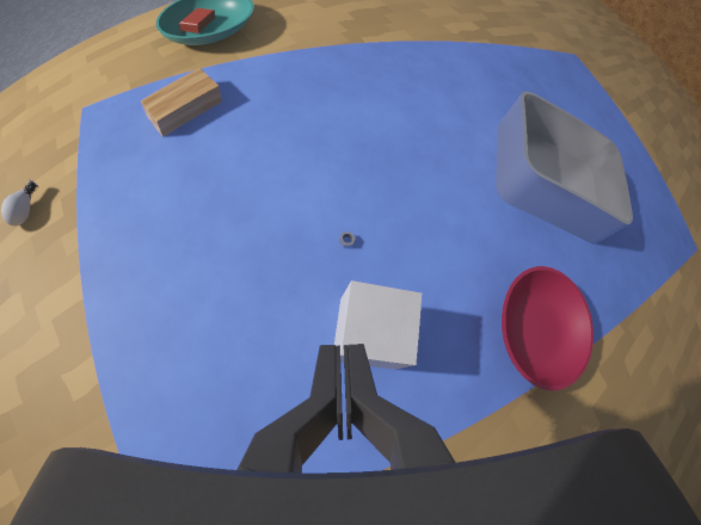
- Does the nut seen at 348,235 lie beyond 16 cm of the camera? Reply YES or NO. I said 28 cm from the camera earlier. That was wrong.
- YES
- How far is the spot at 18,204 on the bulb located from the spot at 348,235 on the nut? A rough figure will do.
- 26 cm
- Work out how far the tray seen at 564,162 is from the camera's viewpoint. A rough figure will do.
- 31 cm
